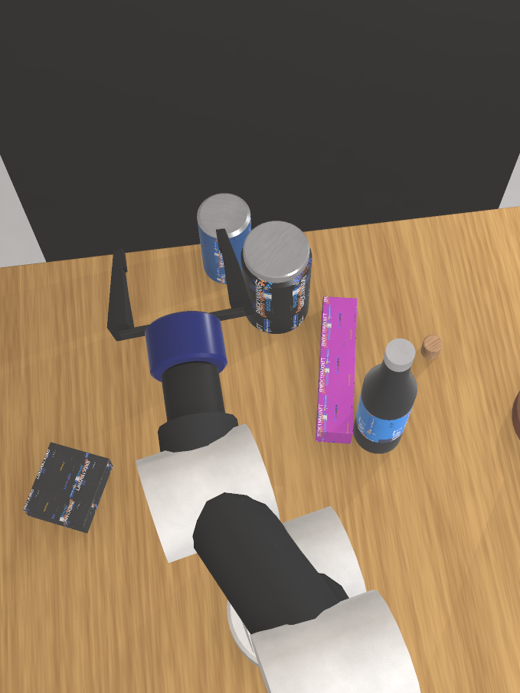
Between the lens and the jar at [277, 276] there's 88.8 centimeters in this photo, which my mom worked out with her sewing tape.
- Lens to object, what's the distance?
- I'll go with the given 88.8 centimeters.
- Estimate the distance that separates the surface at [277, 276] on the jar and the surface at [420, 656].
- 37.3 centimeters
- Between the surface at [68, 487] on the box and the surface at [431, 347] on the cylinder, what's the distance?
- I get 38.8 centimeters.
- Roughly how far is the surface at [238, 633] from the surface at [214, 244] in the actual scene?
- Straight line: 37.6 centimeters.
